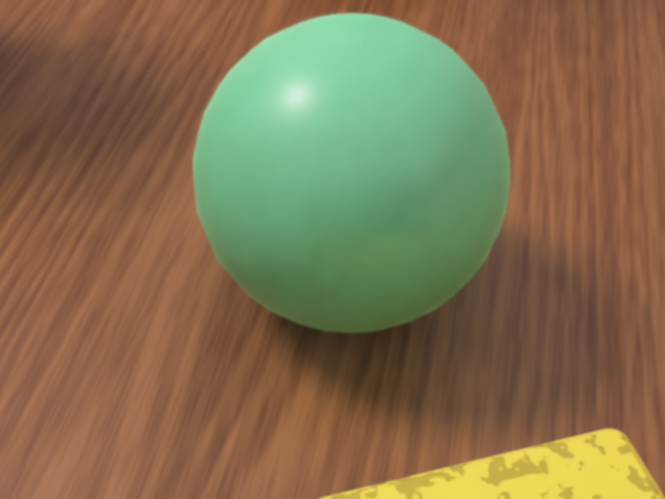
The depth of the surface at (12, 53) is 0.319 m.
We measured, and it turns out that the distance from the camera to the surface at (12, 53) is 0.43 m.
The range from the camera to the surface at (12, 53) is 0.43 m.
